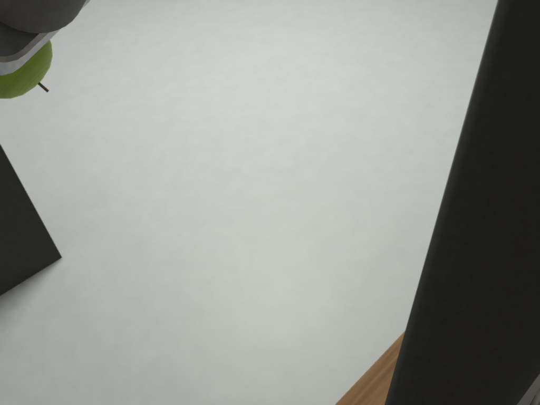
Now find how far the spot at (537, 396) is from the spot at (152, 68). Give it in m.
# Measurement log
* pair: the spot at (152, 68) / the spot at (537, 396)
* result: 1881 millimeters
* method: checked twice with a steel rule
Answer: Straight line: 1.881 m.
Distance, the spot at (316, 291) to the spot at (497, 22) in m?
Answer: Straight line: 1.169 m.
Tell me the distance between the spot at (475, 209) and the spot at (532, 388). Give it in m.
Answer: It comes to 0.425 m.
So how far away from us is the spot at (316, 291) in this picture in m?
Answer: 1.257 m from the camera.
